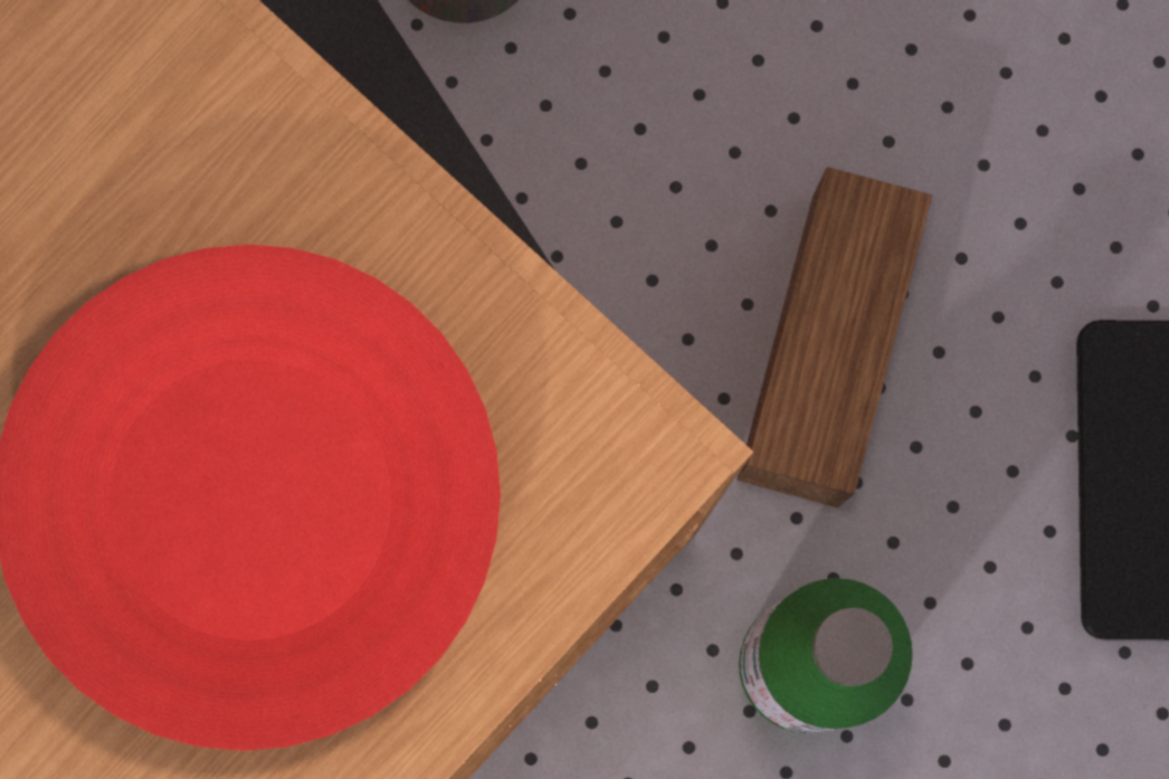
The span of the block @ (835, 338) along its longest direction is 0.145 meters.
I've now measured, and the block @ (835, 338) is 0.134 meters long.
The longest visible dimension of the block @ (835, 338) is 0.134 meters.
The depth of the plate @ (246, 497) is 0.839 meters.
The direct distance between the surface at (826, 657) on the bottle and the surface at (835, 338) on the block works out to 0.174 meters.
